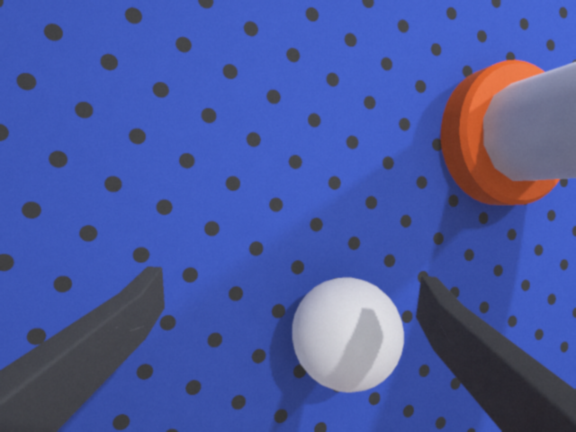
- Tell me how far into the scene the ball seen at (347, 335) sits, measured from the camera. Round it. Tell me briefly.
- Relative to the camera, the ball seen at (347, 335) sits at a depth of 19 cm.
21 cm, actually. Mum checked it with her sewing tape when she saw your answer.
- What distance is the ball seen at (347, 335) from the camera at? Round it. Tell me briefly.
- The z-distance from the camera to the ball seen at (347, 335) is 21 cm.
